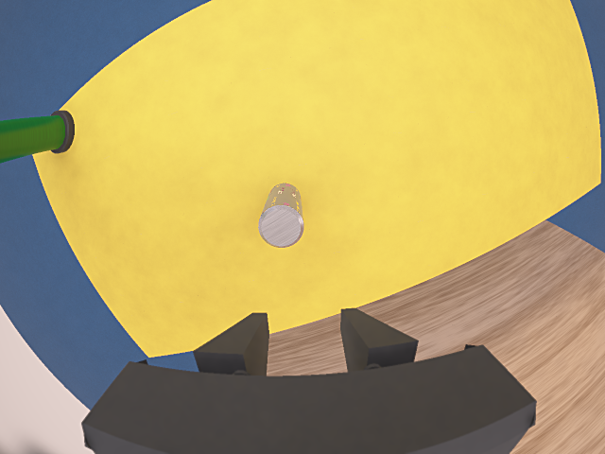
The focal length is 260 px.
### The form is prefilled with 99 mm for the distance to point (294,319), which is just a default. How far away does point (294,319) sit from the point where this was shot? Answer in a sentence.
Its depth is about 510 mm.

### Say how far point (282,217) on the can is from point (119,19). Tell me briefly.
Roughly 1755 mm.

